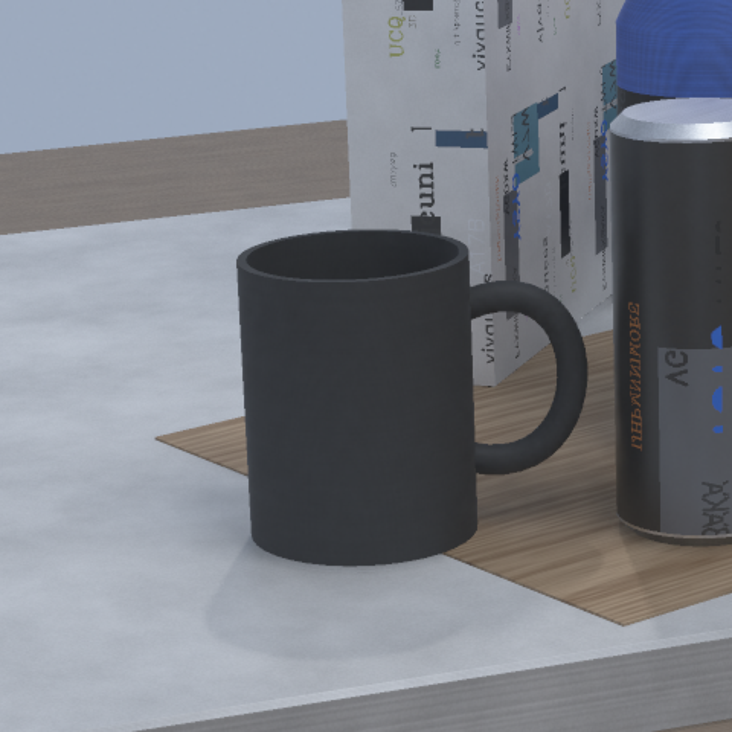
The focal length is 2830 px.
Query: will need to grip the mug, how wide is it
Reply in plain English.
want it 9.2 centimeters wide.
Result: Maybe 10.9 centimeters.
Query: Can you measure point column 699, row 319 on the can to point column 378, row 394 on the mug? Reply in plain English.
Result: Somewhere around 10 centimeters.
